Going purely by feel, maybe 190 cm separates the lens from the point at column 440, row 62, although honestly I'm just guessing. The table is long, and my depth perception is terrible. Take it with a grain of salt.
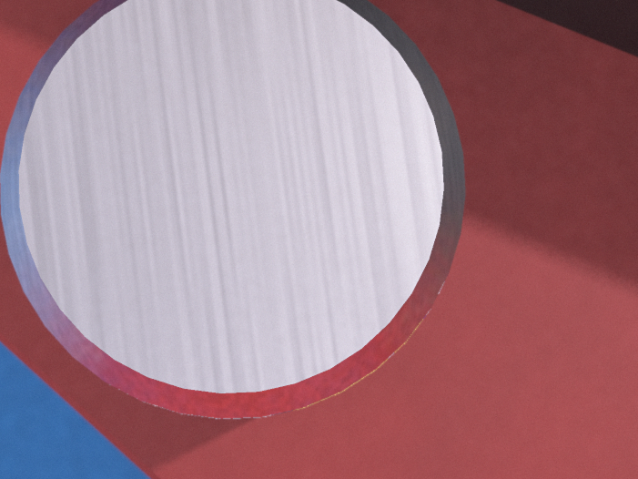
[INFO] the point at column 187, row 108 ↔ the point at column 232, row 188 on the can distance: 1.4 cm
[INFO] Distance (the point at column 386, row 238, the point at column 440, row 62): 12.7 cm
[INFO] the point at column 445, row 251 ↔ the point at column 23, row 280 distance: 6.6 cm
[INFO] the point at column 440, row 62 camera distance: 28.4 cm
